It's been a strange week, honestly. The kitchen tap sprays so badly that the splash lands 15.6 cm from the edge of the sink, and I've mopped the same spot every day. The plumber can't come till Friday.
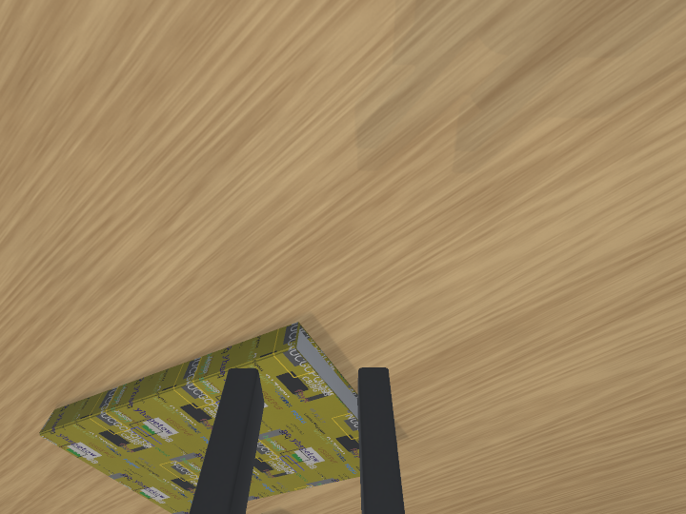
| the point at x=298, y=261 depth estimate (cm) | 20.2 |
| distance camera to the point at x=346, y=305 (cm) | 21.8 |
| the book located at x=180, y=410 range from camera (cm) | 24.9 |
